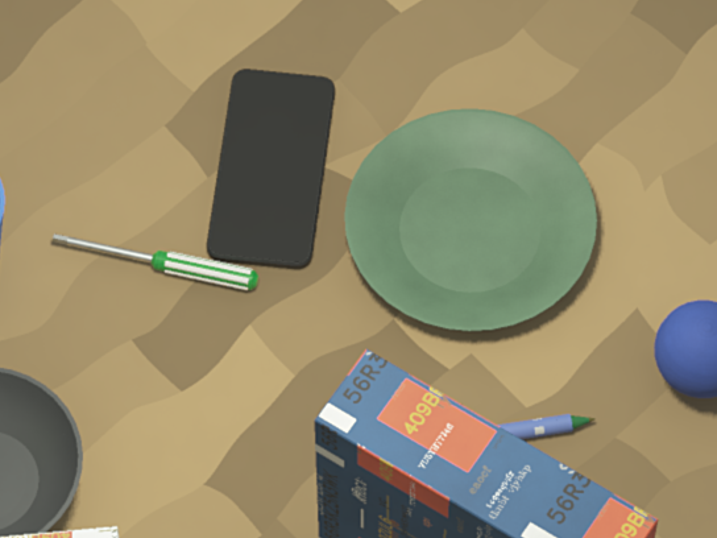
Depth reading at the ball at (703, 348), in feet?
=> 7.1 feet
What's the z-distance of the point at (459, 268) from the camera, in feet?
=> 7.3 feet
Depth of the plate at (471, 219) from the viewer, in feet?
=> 7.4 feet
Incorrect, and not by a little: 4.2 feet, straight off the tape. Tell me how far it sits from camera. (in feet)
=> 4.2 feet
